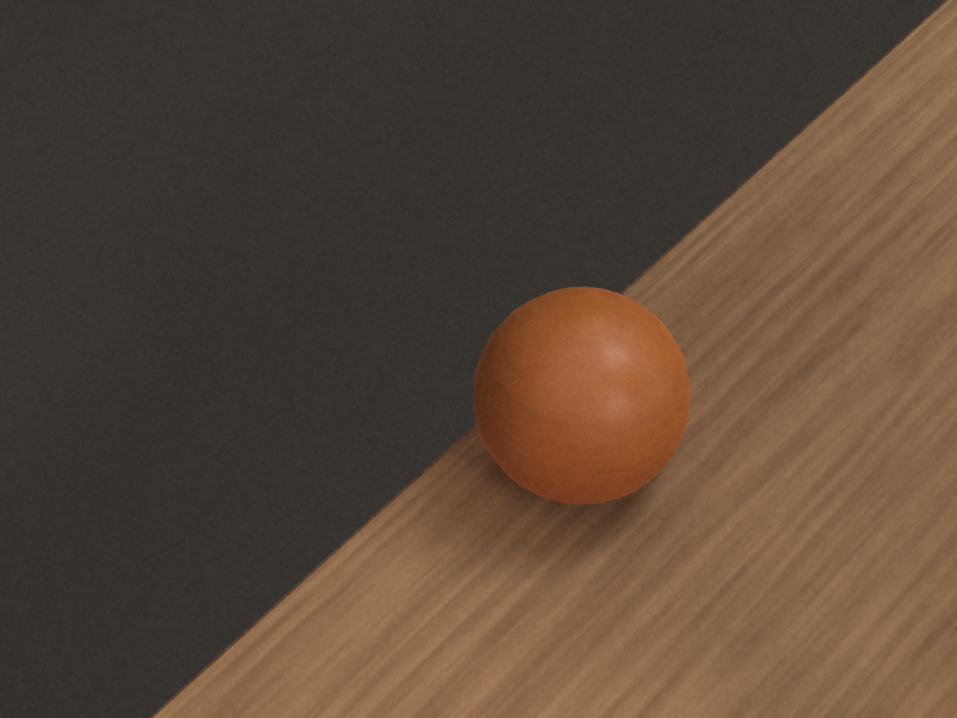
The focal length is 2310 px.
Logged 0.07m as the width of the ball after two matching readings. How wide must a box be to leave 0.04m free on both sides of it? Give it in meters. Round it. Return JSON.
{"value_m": 0.15}

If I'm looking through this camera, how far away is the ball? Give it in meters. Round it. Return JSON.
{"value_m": 0.73}

